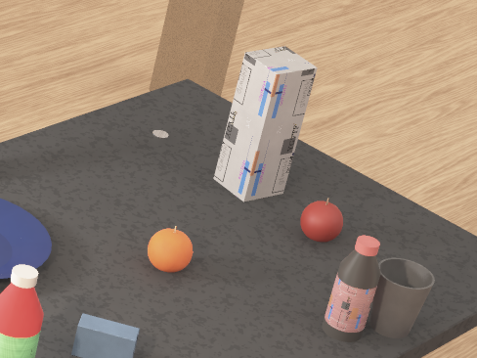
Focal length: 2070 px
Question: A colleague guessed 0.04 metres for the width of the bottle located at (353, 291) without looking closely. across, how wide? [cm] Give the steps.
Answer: Depth ~ 267.4 cm
Edge pixels: (334, 282), (373, 294)
Span in pixels = sqrt((373 - 334)**2 + (294 - 282)**2) = 41 px
Real span = depth * span in pixels / focal length = 267.4 * 41 / 2070 = 5.3 cm
